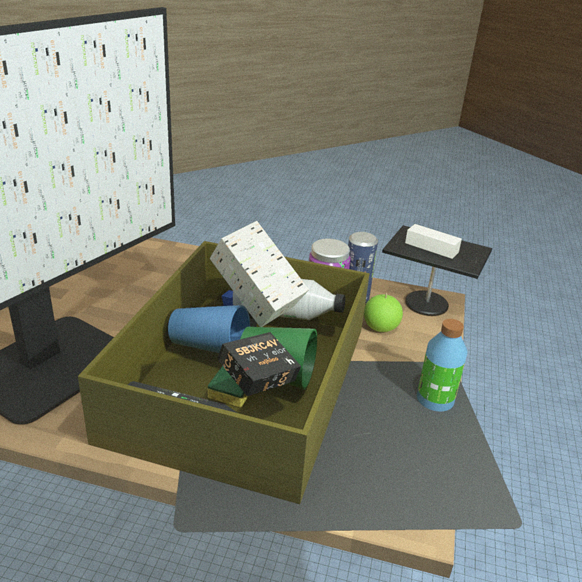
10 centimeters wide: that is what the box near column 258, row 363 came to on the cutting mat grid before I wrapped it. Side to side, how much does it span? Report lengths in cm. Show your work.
Real size = 10.0 cm (as stated)
So the width is 10.0 cm.
